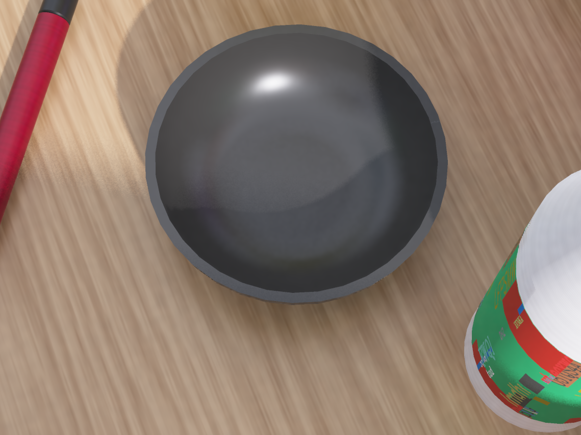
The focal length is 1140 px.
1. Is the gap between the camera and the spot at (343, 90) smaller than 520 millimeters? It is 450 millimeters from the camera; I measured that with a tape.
Yep.
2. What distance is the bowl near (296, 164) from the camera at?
447 millimeters.
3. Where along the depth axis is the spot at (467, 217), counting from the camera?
445 millimeters.
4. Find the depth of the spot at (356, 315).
431 millimeters.
